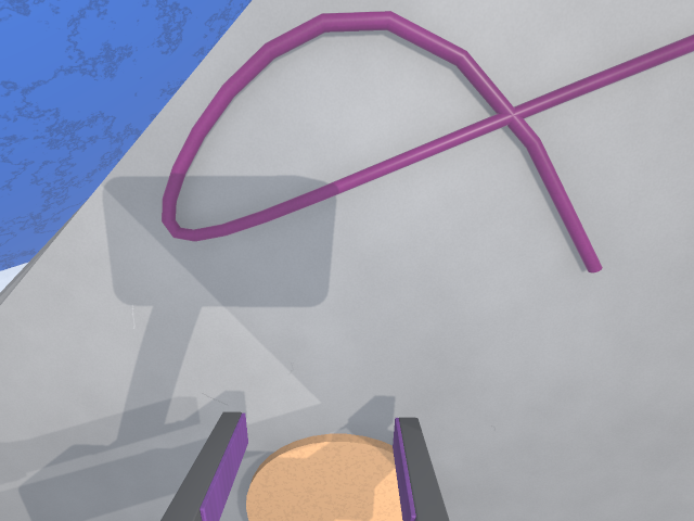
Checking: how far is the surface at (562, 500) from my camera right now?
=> 15cm
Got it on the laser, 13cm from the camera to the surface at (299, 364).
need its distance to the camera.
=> 13cm
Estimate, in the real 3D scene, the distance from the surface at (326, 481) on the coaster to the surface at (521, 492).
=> 10cm
